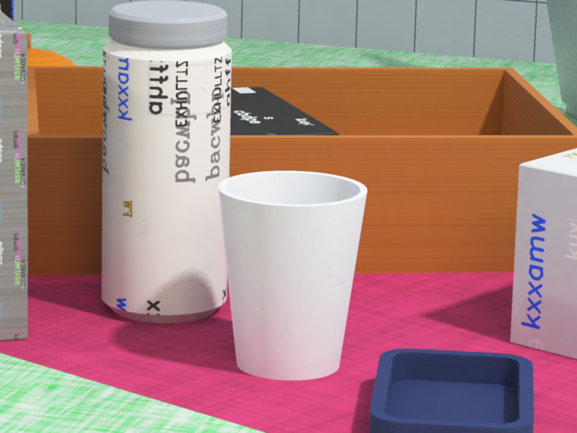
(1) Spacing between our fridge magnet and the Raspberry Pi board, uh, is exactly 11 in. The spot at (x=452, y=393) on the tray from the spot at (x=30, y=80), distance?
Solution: Around 16.5 in, point to point.
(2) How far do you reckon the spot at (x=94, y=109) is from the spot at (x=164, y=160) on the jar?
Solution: Around 11.5 in, point to point.
